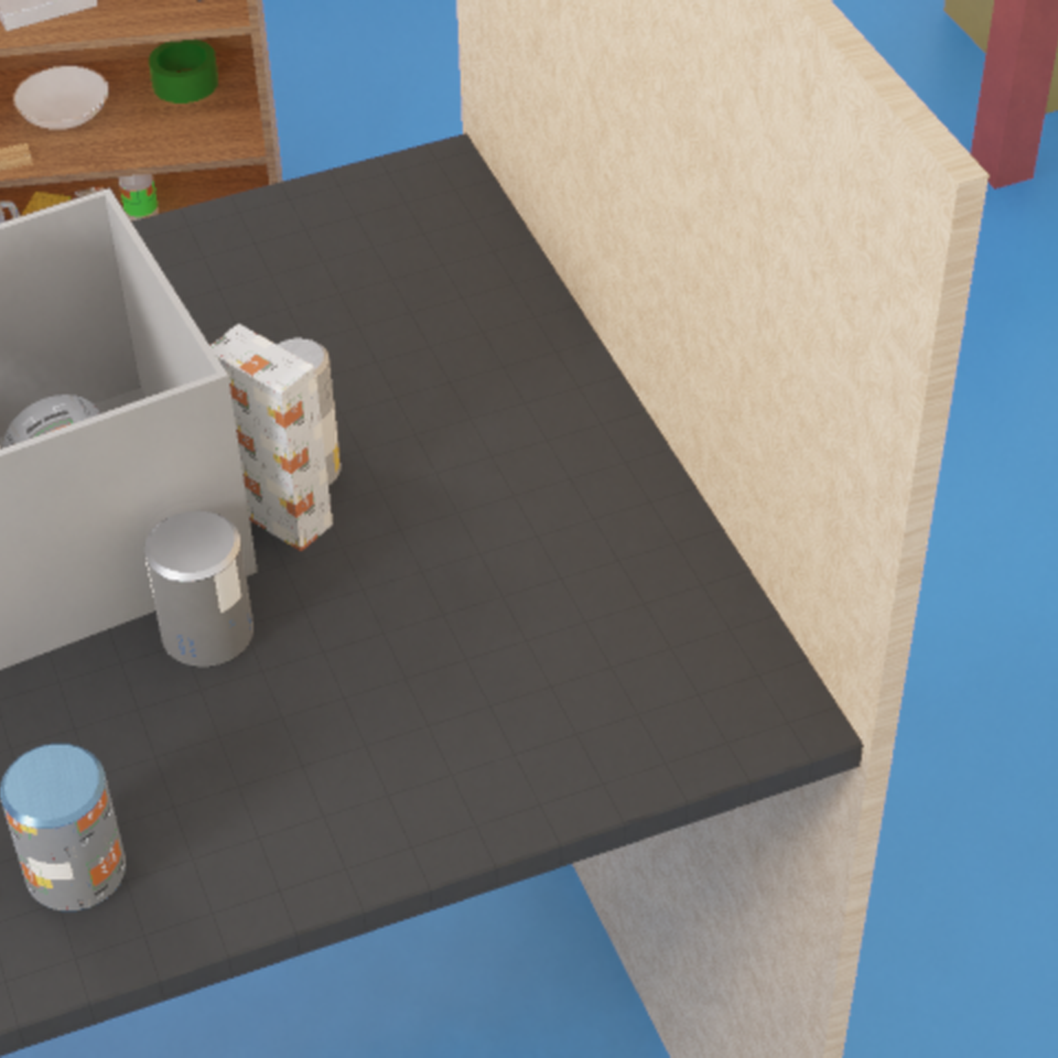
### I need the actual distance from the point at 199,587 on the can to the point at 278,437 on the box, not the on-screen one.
0.5 ft

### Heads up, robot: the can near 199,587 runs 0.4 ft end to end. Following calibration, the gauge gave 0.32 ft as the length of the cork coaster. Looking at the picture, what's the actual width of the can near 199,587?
0.2 ft

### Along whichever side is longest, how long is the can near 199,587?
0.4 ft

